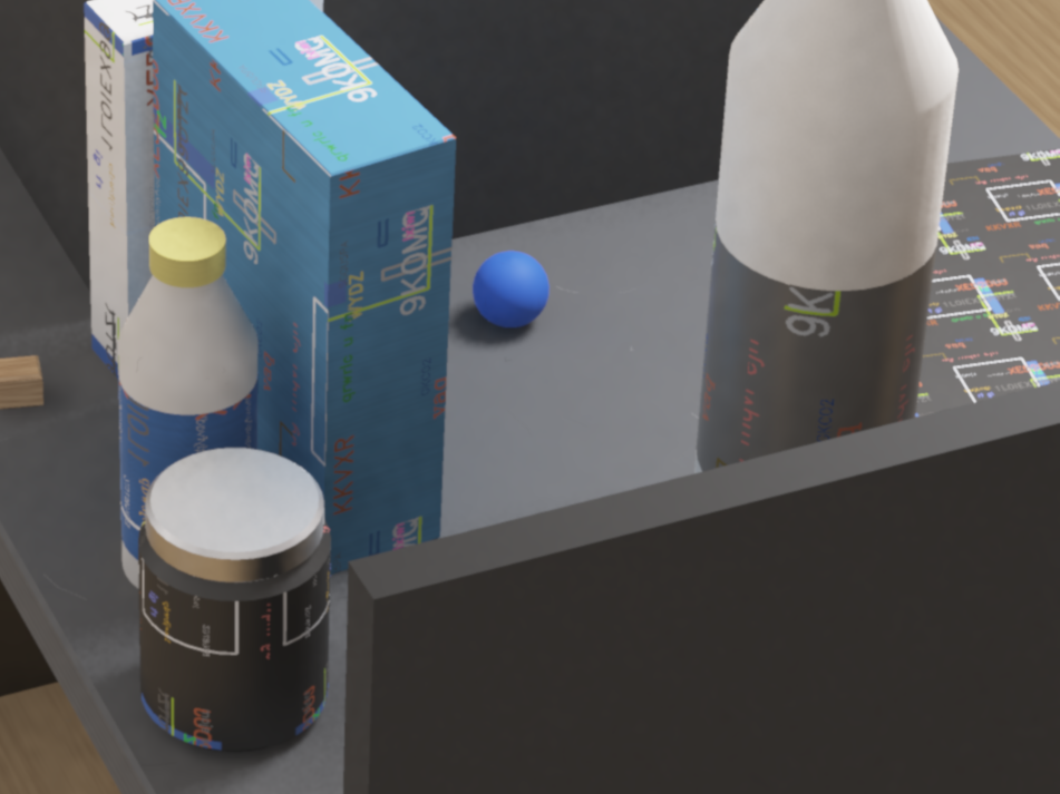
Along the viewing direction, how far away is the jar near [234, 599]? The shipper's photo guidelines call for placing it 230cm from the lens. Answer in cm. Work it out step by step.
Actual span ≈ 11.8 cm
Opposite edges: (234, 448), (234, 751)
Span in the image = 751 − 448 = 303 px
Focal length ≈ 4210 px
Depth = focal length × actual span / span in the image = 4210 × 11.8 / 303 = 164.0 cm
